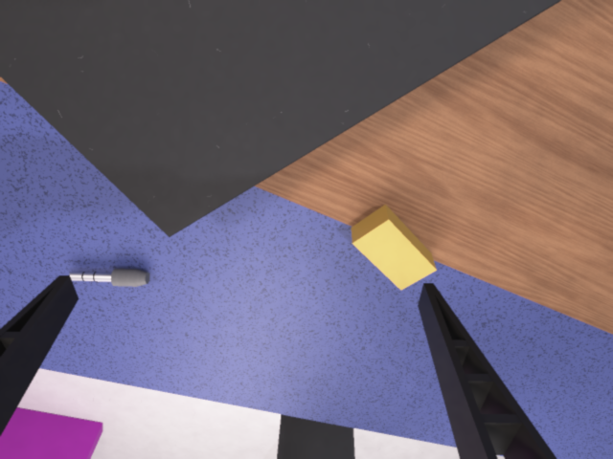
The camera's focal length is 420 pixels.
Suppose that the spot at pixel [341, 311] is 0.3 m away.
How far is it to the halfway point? 0.15 m
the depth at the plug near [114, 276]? about 0.276 m
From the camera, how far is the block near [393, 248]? about 0.243 m
